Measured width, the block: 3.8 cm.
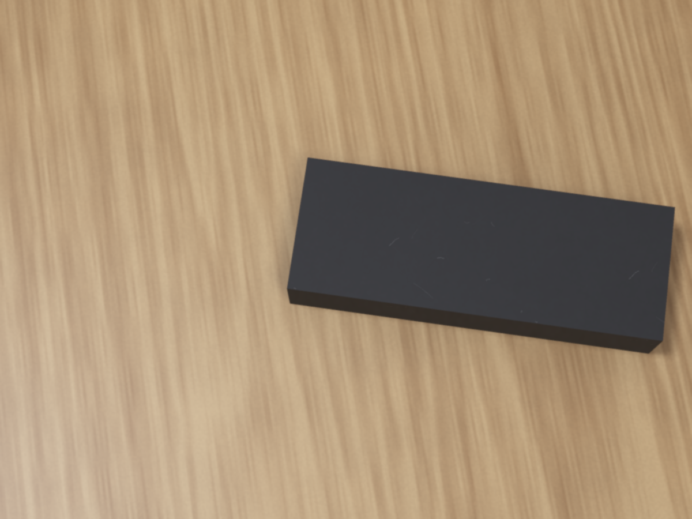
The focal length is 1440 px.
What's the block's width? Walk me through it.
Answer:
Actual size ≈ 3.8 cm (from the question)
Answer: 3.8 cm
